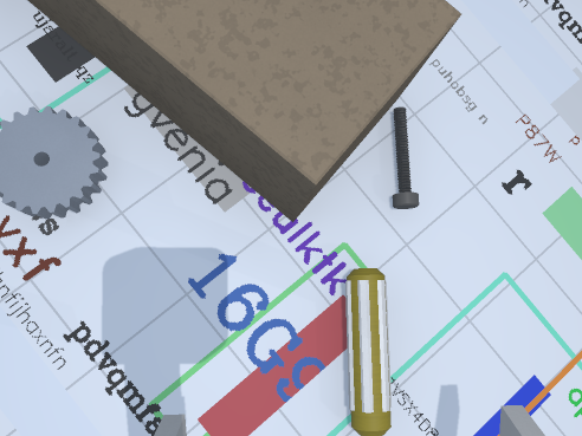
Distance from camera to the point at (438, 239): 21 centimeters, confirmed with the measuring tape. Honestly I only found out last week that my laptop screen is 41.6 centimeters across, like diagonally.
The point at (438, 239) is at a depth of 21 centimeters.
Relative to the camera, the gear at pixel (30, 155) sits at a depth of 18.9 centimeters.
